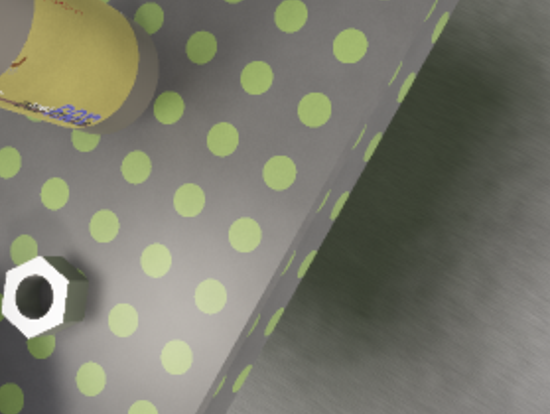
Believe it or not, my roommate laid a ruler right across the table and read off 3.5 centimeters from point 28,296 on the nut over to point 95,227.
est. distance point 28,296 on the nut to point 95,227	3.5 centimeters
